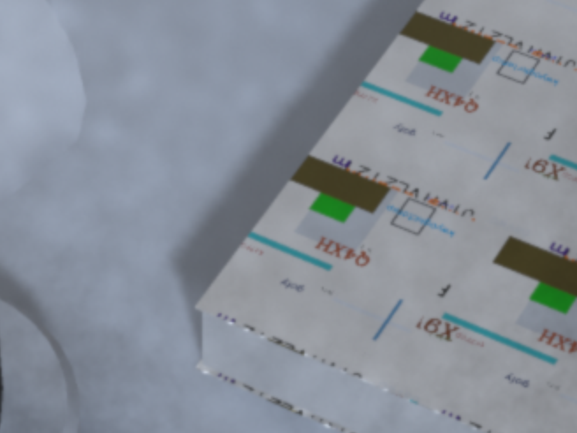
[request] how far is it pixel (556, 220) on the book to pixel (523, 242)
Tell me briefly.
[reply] Close to 1.5 cm.
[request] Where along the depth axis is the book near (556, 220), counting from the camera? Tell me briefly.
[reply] Around 98.7 cm.
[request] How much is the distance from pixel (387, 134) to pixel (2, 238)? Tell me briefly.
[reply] About 14.2 cm, straight-line.
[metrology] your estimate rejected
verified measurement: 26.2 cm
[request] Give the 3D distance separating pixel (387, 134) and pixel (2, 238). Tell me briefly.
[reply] It's 26.2 cm.
